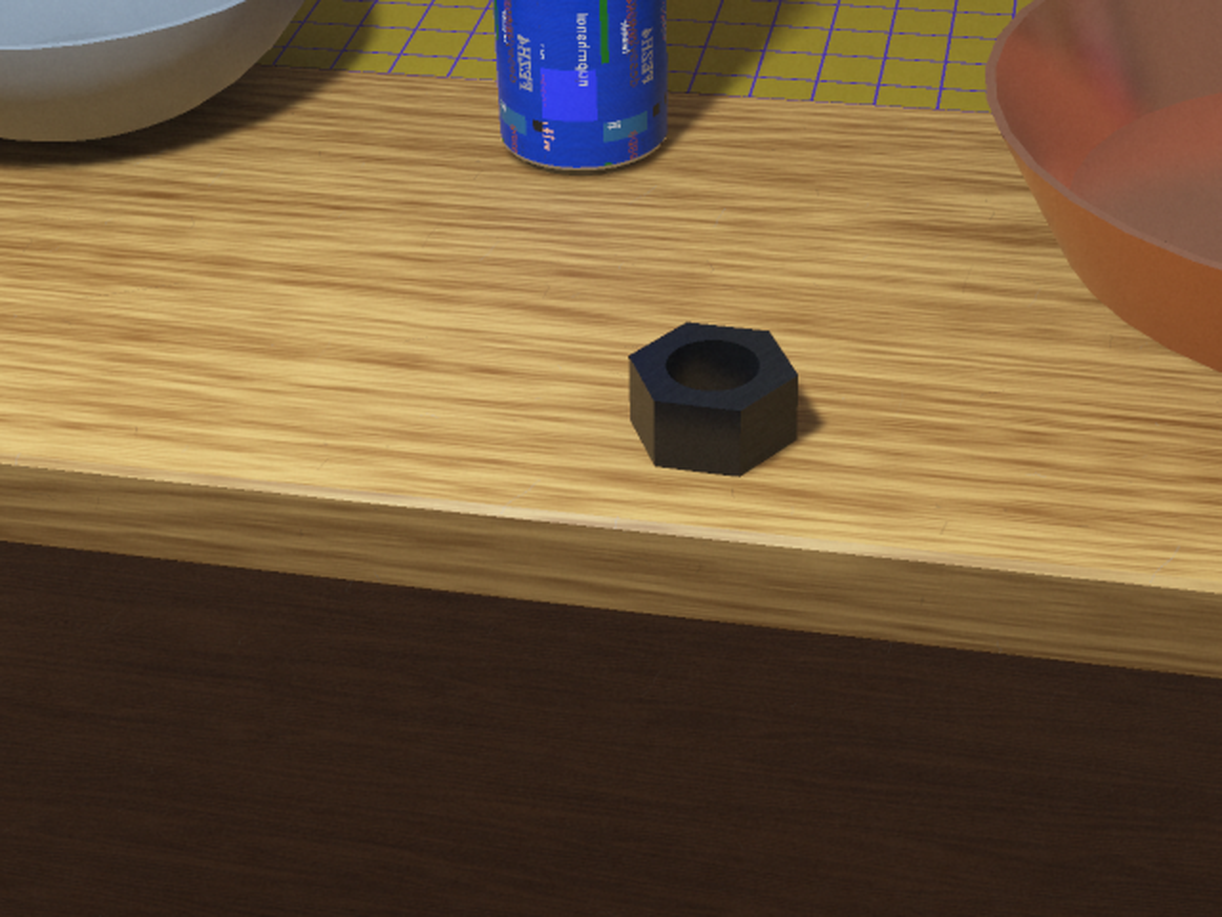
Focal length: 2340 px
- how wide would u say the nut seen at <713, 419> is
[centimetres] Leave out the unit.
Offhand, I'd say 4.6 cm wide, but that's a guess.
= 4.3
